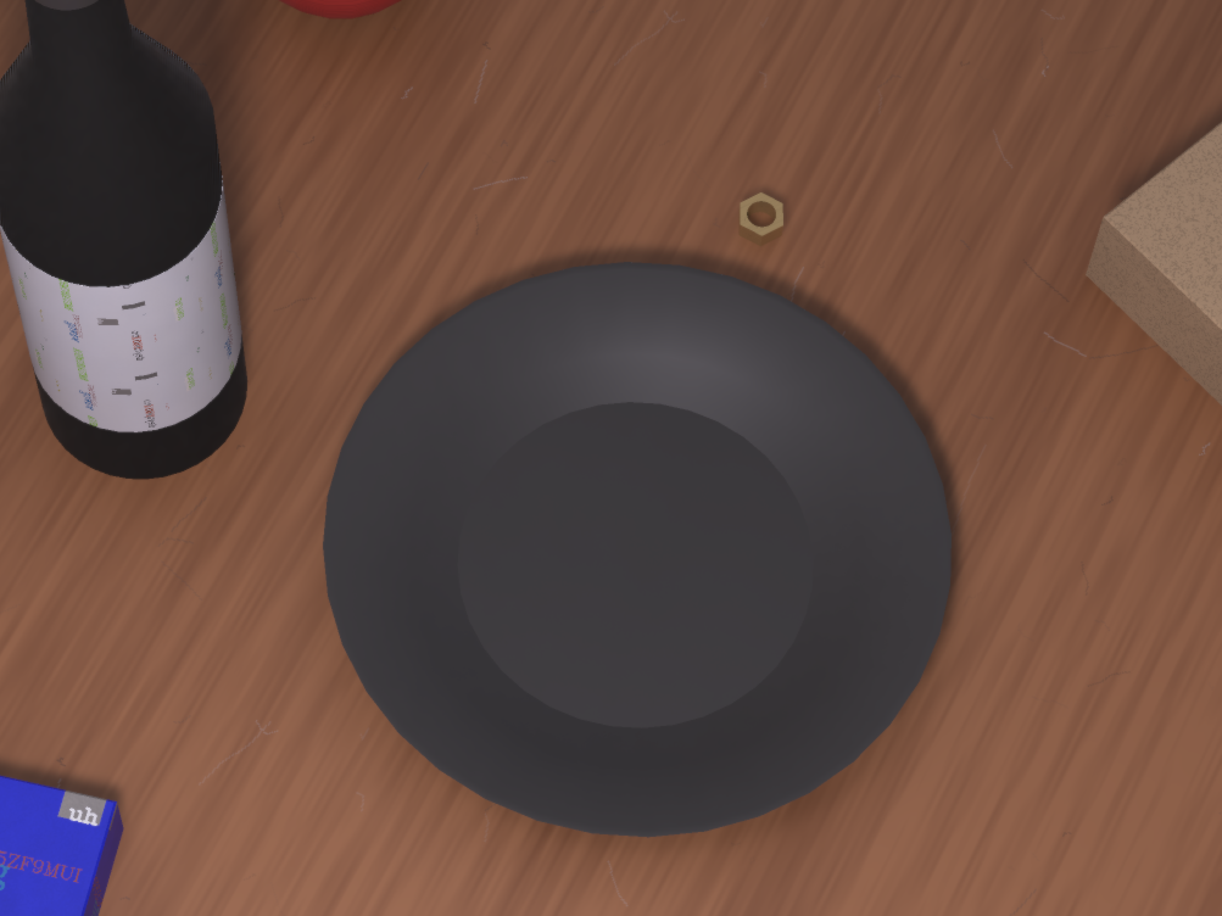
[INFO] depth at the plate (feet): 4.6
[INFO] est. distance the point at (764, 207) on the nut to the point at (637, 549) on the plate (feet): 0.5
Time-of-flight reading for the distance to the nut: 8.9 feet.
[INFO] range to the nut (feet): 8.9
